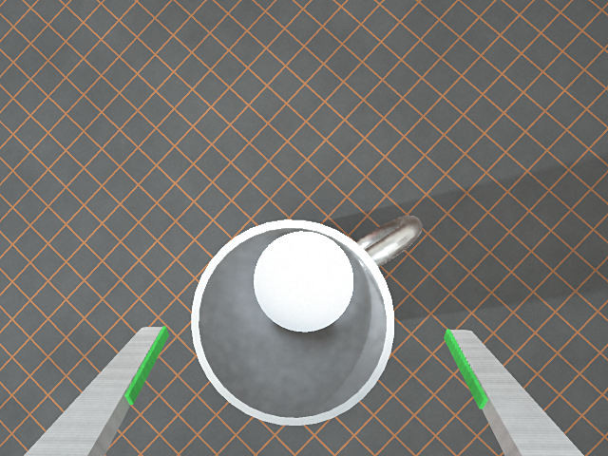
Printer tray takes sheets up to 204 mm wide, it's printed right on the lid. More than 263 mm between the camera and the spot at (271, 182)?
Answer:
No.
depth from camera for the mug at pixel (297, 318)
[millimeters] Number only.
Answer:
210
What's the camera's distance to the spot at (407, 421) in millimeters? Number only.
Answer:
209
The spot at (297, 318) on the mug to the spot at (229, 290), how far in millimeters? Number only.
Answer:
76
